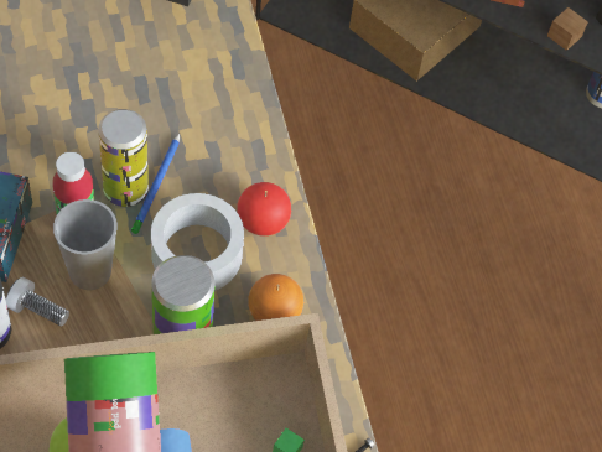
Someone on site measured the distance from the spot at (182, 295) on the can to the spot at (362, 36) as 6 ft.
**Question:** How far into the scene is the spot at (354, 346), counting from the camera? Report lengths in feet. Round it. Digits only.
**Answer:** 10

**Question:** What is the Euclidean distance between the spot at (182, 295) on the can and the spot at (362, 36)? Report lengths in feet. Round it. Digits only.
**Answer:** 6

